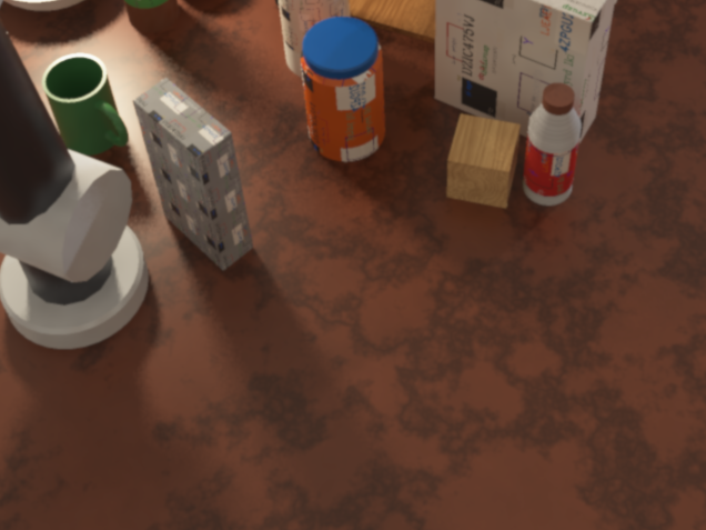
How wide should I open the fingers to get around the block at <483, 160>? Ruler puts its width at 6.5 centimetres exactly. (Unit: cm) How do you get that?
Actual size ≈ 6.5 cm (from the question)
No estimate is needed, so the answer is 6.5 cm.
